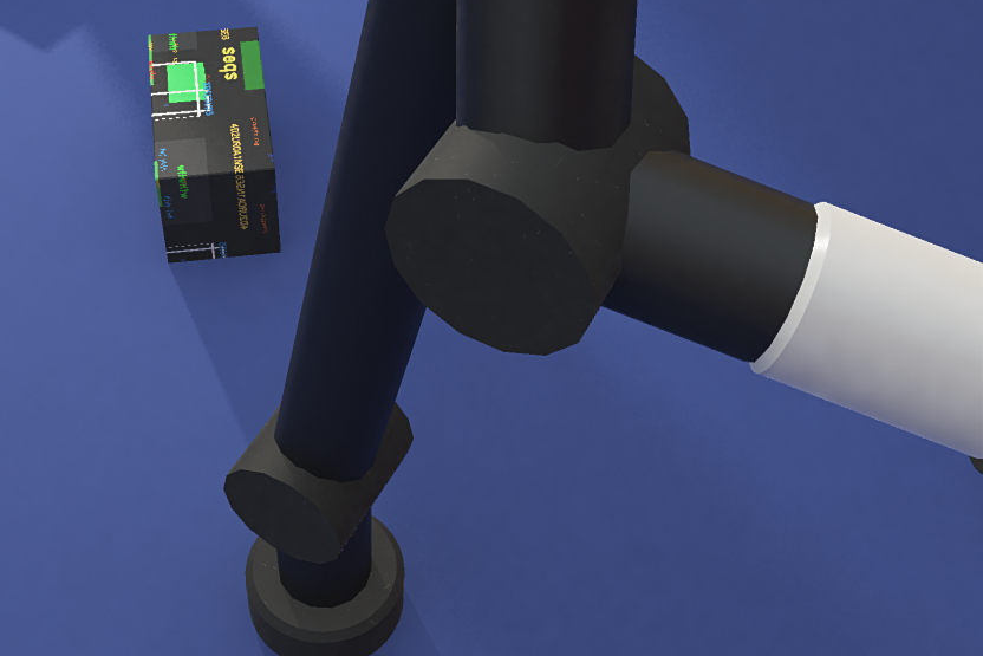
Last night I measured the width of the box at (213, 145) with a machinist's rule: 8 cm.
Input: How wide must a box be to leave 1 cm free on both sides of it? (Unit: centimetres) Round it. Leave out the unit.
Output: 10
